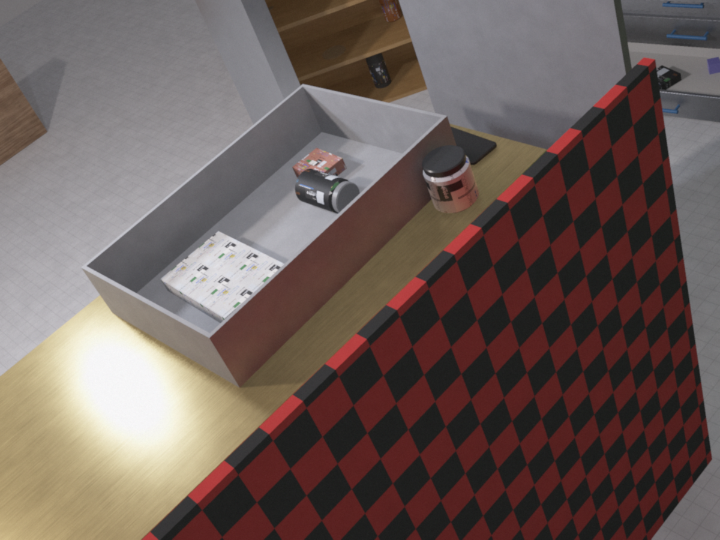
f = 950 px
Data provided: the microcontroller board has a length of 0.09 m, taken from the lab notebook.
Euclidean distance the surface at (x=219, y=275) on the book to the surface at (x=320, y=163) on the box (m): 0.33
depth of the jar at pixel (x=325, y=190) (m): 1.77
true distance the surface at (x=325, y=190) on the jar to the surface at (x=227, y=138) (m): 2.14
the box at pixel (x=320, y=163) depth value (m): 1.91
